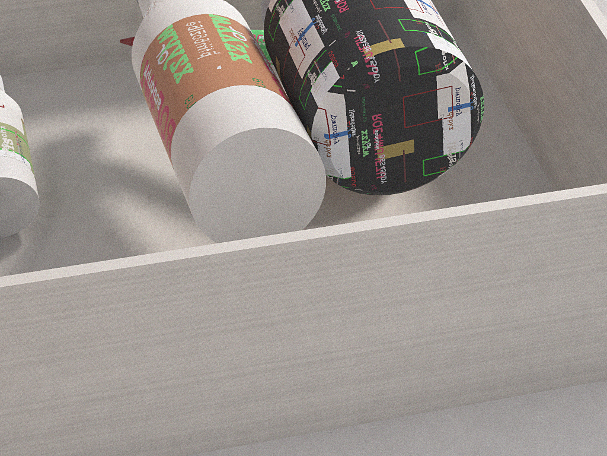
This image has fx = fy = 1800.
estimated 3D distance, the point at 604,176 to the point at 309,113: 7 inches.
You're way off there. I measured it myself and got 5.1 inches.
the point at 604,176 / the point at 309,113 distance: 5.1 inches.
